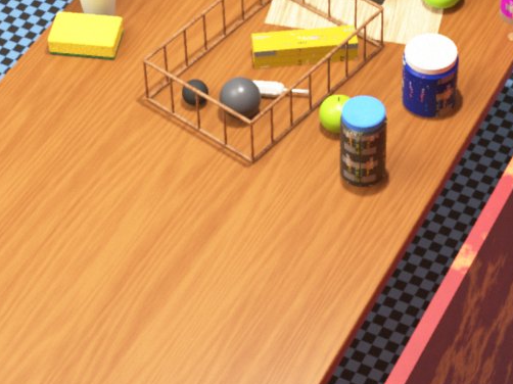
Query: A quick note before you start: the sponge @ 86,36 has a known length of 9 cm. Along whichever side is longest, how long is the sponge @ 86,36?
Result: From what you told me, 9 cm.
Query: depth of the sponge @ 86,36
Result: 226 cm.
